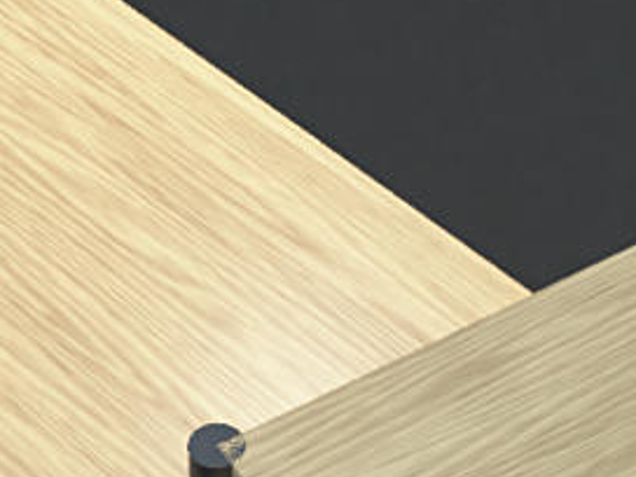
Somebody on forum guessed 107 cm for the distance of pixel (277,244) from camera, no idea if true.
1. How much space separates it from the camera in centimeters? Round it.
~189 cm.
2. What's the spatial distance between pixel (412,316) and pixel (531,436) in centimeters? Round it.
~74 cm.
